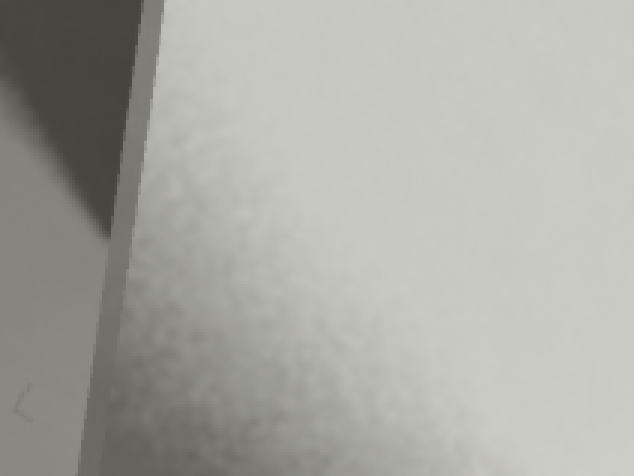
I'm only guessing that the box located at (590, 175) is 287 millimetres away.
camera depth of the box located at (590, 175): 46 millimetres
